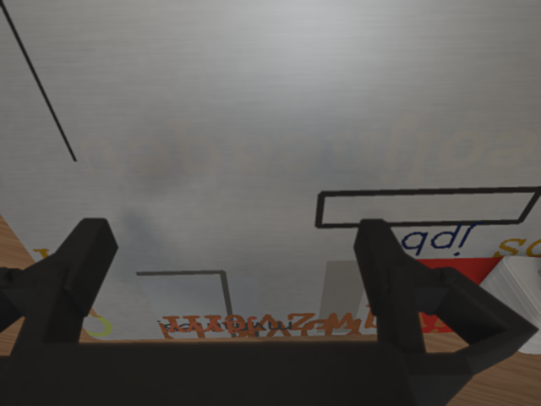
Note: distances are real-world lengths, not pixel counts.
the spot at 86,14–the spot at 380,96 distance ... 0.092 m.
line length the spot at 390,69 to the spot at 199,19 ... 0.06 m.
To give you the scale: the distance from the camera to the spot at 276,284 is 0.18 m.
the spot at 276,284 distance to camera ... 0.18 m.
